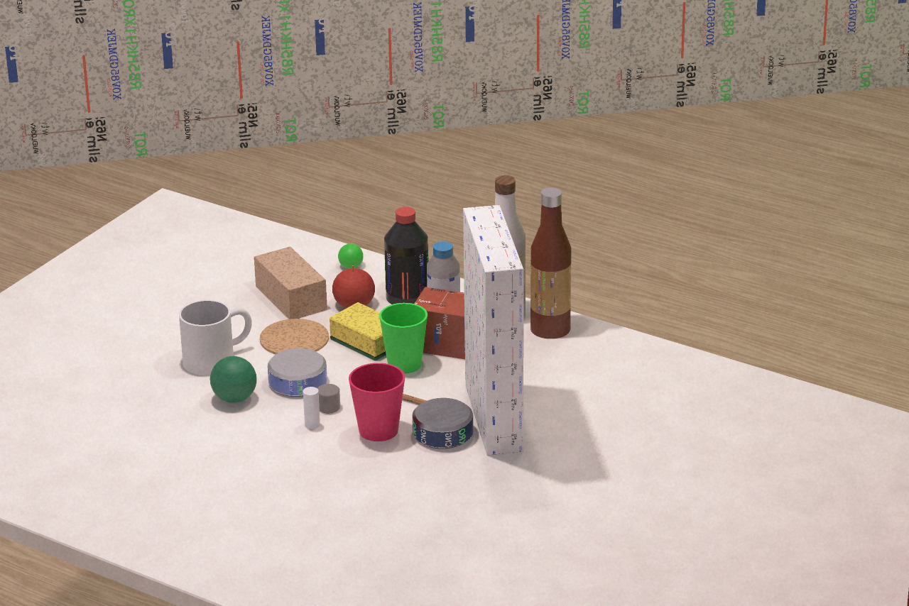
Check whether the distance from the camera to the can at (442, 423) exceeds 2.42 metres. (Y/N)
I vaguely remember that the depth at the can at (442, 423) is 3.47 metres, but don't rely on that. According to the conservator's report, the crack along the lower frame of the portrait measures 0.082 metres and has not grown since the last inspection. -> Y
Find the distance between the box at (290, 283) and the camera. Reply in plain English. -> It's roughly 3.74 metres from the lens.
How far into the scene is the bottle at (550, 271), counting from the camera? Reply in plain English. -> I'd say 3.64 metres.
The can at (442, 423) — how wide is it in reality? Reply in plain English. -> Close to 0.08 metres.
